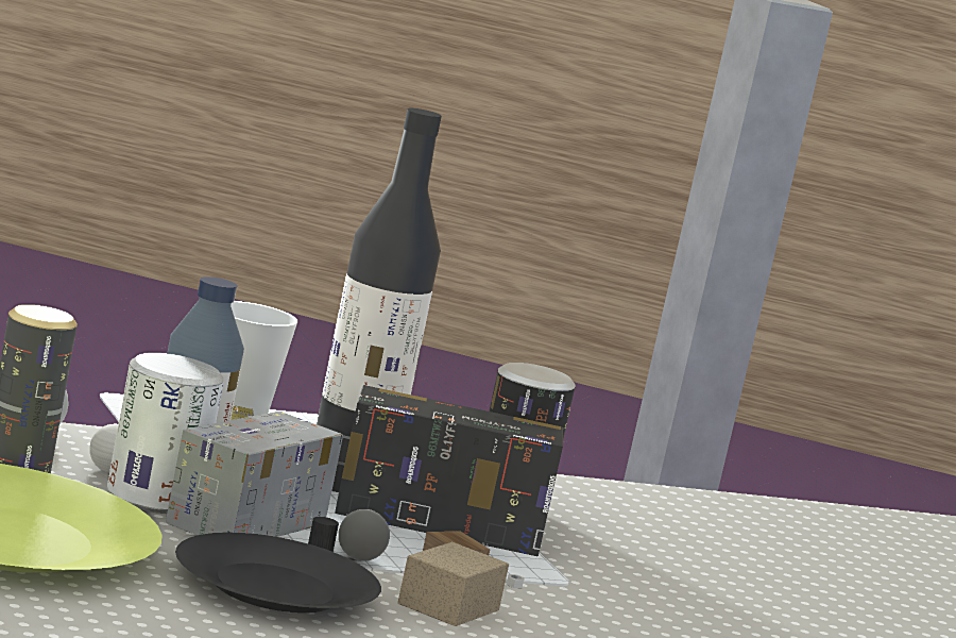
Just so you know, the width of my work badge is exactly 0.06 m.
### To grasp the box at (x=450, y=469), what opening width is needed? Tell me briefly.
I'd put it at 0.1 m.

